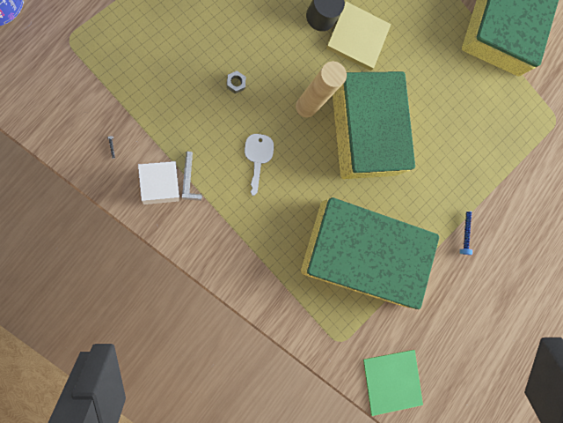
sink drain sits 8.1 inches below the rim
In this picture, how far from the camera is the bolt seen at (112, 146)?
Approximately 17.2 inches
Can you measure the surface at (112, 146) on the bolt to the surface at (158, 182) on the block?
Approximately 2.3 inches
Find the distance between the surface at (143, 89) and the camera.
Approximately 17.7 inches
